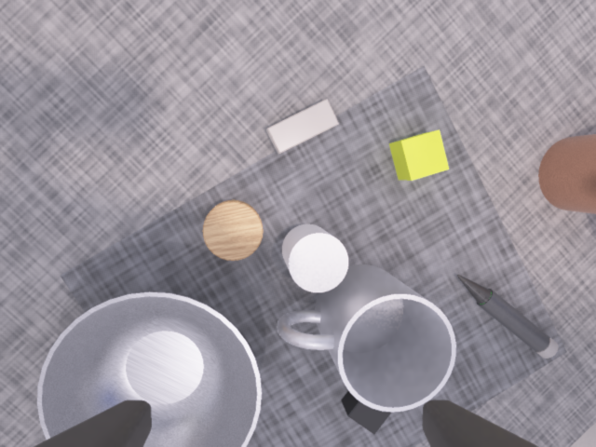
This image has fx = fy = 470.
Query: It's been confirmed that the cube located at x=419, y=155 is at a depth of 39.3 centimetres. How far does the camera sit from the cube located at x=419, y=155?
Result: 39.3 centimetres.
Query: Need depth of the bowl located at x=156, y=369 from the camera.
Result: 41.7 centimetres.
